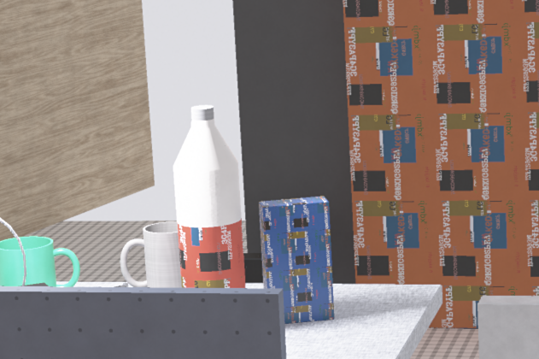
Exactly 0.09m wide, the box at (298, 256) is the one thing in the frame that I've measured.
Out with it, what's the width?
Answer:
0.09m wide.
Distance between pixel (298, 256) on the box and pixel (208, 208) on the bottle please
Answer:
Straight line: 0.15m.
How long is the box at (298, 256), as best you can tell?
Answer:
It's 0.17m long.
